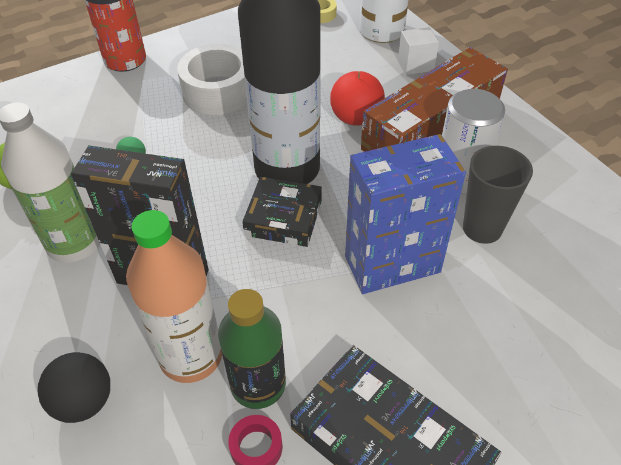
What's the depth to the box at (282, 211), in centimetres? 77.7 cm
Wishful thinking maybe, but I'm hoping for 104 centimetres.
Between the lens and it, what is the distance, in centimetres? 77.7 cm
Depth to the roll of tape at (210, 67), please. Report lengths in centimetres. 97.5 cm
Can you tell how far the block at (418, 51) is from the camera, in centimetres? 95.8 cm
